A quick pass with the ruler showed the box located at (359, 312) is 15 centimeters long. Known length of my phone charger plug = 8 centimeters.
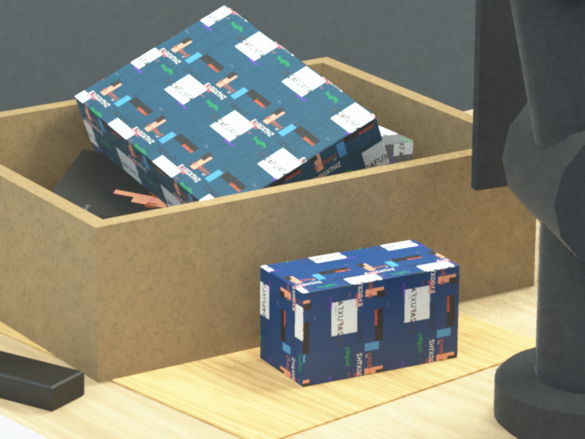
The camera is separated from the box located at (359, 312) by 222 centimeters.
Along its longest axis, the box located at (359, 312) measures 15 centimeters.
